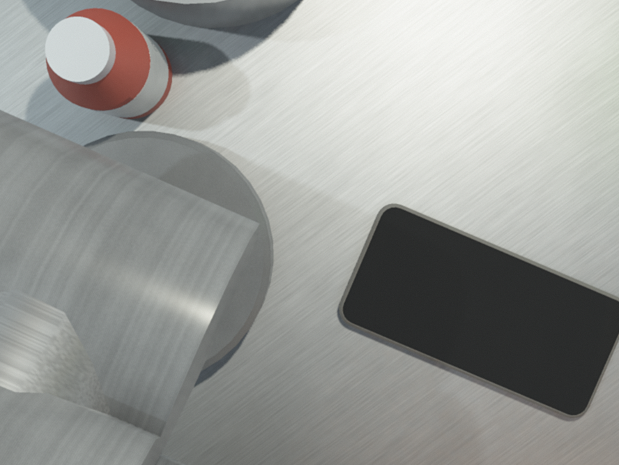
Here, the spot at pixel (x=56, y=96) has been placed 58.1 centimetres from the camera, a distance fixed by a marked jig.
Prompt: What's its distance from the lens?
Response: 58.1 centimetres

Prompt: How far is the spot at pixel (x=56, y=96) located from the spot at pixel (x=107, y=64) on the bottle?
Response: roughly 13 centimetres

